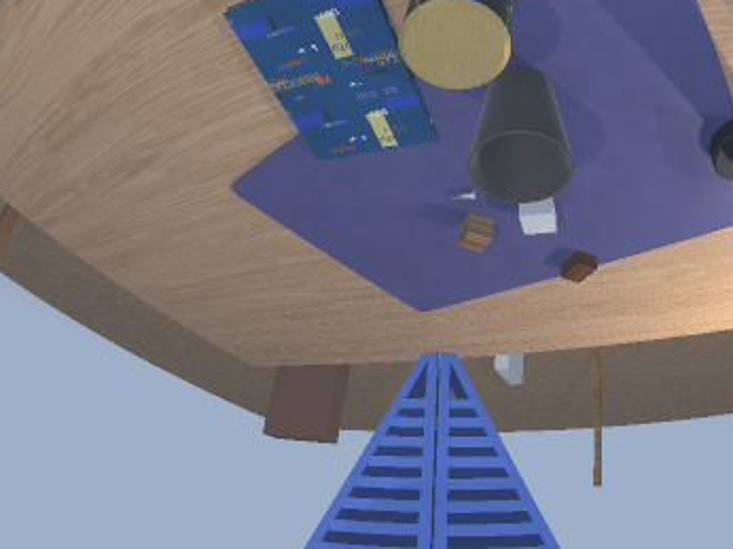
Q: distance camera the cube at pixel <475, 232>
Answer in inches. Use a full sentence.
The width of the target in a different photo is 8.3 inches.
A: The distance between the lens and the cube at pixel <475, 232> is 23.2 inches.
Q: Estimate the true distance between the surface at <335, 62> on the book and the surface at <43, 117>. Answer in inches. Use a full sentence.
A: The straight-line distance between the surface at <335, 62> on the book and the surface at <43, 117> is 18.7 inches.
